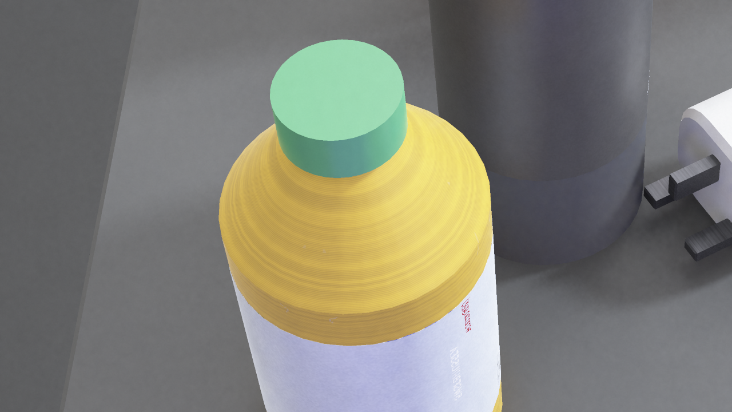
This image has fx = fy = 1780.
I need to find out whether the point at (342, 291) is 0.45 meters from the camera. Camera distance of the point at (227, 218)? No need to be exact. 0.42 meters
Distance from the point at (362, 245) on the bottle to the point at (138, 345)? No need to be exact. 0.14 meters
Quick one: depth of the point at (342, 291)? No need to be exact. 0.41 meters
